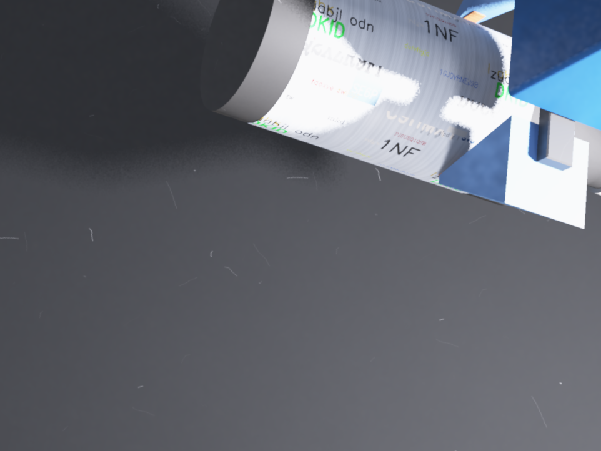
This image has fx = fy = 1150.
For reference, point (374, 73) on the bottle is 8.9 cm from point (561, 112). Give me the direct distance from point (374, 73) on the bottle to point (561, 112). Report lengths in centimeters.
8.9 cm
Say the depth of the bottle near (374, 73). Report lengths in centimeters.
53.3 cm
